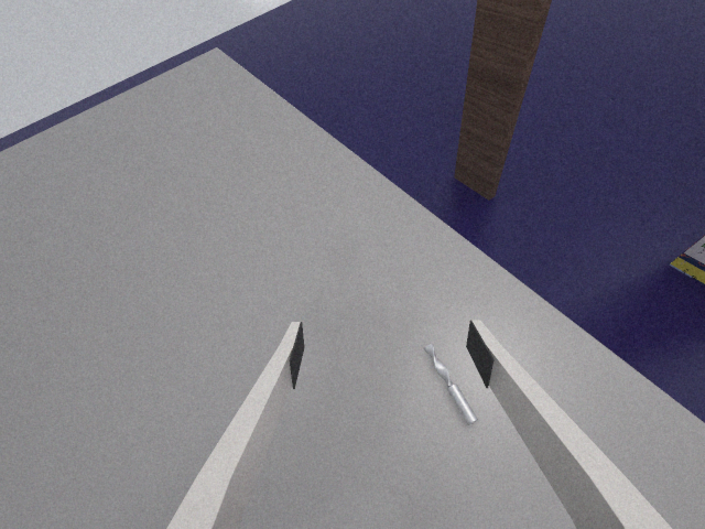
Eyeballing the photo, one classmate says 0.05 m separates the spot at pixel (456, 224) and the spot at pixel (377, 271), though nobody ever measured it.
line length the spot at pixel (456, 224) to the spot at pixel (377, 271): 1.27 m
